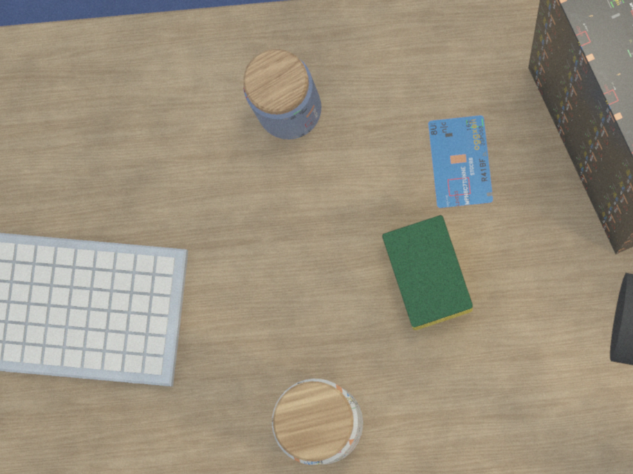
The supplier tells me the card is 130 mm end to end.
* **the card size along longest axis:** 130 mm
